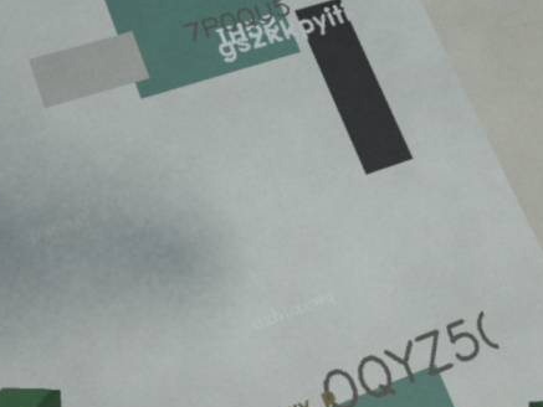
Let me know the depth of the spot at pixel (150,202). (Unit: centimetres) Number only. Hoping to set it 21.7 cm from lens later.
23

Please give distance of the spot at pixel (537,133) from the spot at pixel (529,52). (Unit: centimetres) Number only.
3.4

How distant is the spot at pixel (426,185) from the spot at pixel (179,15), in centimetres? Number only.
11.1

